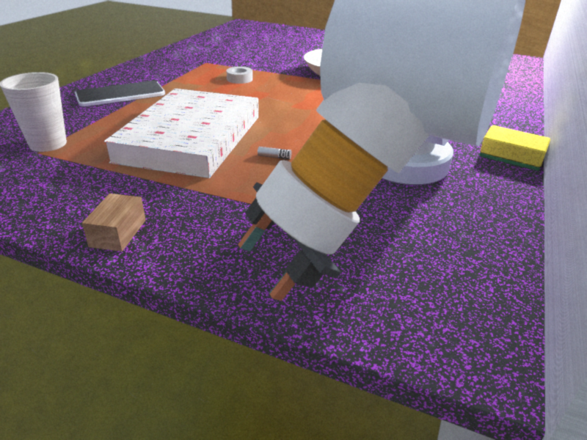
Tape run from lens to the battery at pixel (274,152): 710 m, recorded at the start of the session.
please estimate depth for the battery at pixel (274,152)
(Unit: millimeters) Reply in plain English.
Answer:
That 710 m doesn't fit this picture. I'd estimate 710 mm.
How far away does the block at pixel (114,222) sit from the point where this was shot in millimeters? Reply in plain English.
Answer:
Depth: 514 mm.
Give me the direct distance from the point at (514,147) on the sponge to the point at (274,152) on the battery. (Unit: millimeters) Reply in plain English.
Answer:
approx 359 mm
